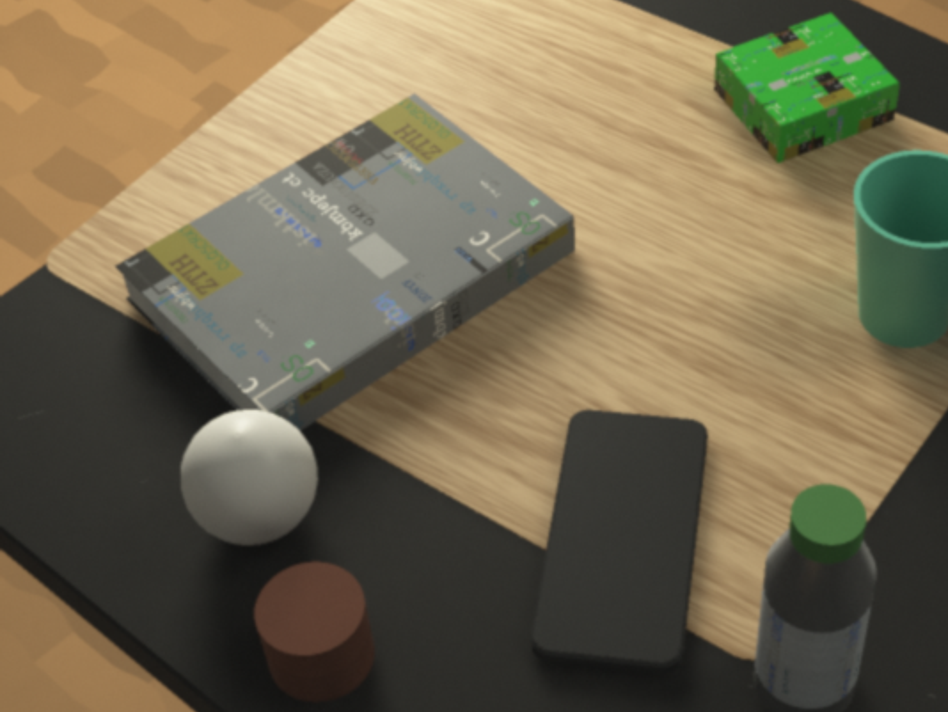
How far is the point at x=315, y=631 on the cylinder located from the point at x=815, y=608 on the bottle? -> 222 millimetres
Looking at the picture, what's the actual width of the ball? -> 63 millimetres
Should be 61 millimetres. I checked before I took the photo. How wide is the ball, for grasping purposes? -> 61 millimetres
